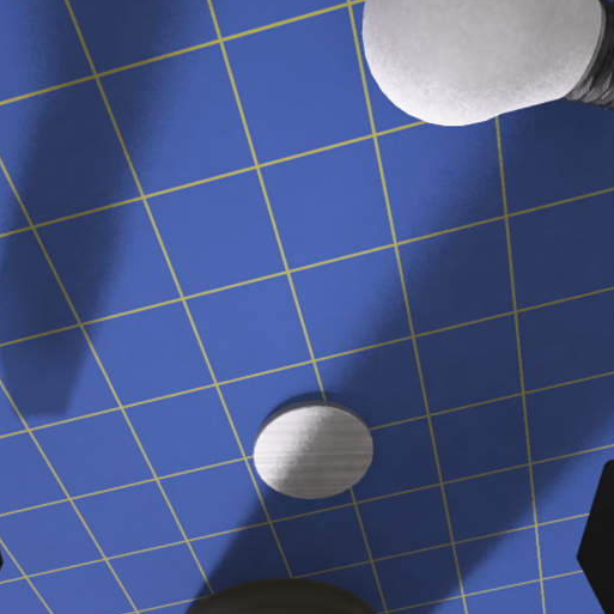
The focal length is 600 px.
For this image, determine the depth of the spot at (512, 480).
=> 12.3 centimeters
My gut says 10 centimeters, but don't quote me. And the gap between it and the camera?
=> 12.3 centimeters
